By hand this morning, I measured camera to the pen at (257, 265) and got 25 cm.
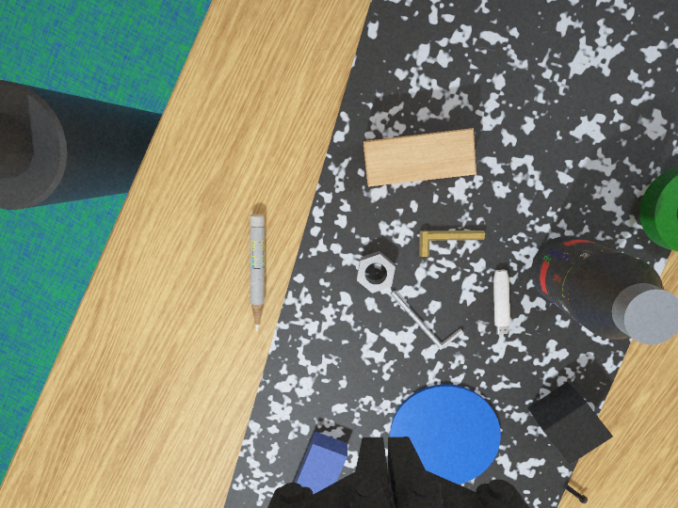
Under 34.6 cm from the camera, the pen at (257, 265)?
Yep

